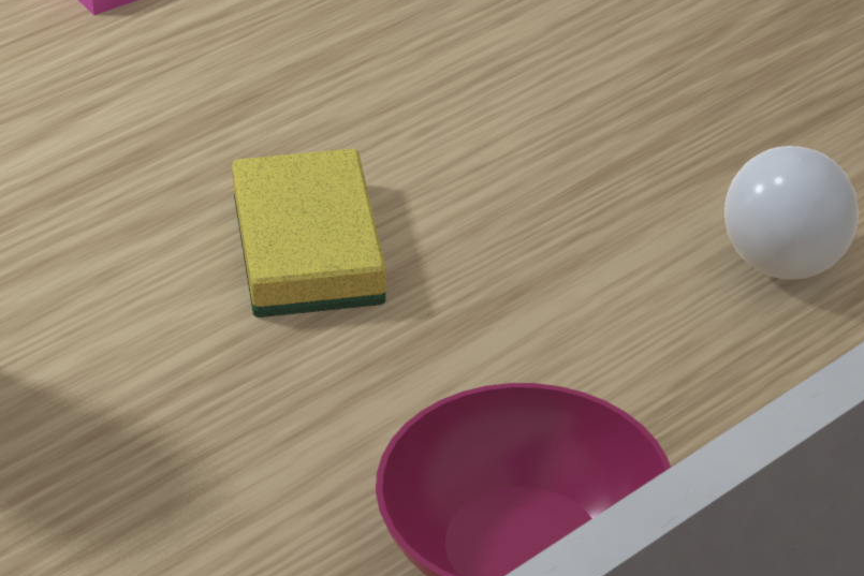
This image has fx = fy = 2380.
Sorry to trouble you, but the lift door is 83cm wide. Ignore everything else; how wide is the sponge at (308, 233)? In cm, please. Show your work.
Depth ≈ 117.6 cm
Opposite edges: (241, 239), (375, 225)
Size in pixels = √((375 - 241)² + (239 - 225)²) = 135 px
Physical size = depth × size in pixels / focal length = 117.6 × 135 / 2380 = 6.7 cm
